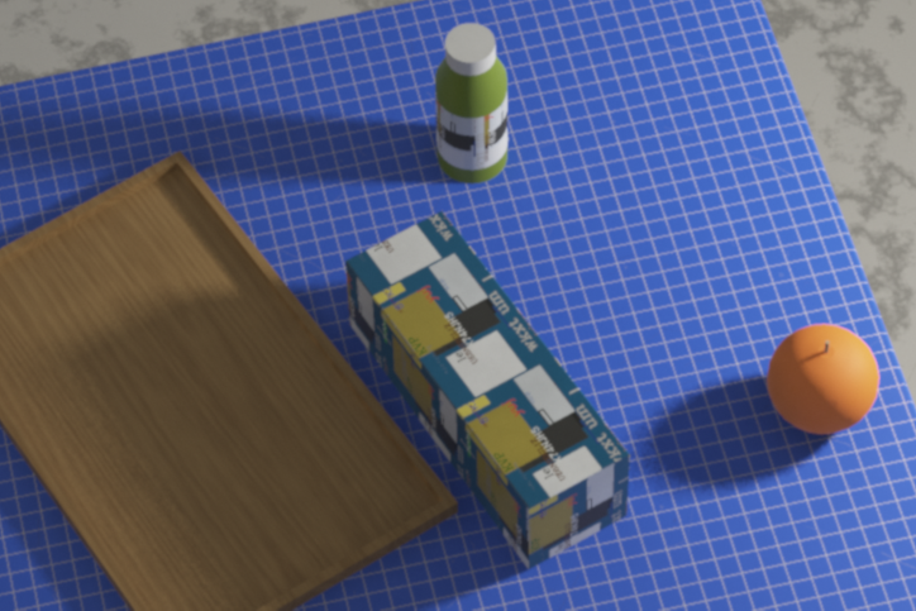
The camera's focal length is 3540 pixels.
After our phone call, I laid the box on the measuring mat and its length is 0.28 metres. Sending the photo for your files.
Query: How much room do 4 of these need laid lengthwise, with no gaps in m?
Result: 1.12 metres.
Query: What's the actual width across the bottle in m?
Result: 0.06 metres.
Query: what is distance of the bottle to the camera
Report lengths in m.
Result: 2.83 metres.
